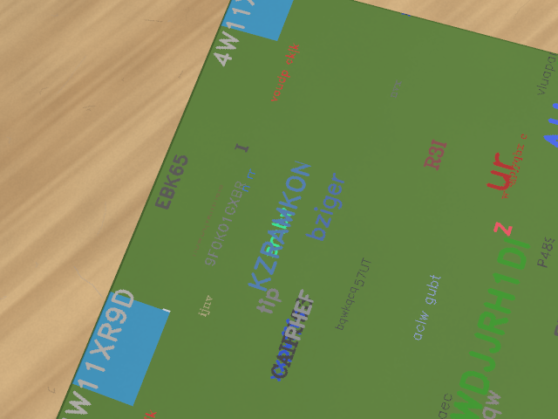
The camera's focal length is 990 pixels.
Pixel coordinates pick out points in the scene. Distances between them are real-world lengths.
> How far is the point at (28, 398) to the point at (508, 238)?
About 17 cm
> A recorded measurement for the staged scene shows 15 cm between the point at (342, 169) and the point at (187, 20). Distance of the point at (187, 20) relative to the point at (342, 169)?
15 cm
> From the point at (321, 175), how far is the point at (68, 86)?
About 16 cm
